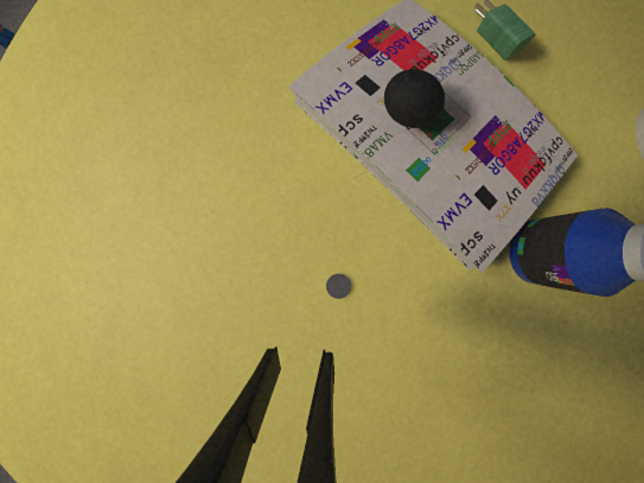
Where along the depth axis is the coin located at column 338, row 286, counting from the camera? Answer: 24.1 centimetres
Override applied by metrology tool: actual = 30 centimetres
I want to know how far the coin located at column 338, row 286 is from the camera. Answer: 30 centimetres
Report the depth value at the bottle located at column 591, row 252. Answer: 16.6 centimetres
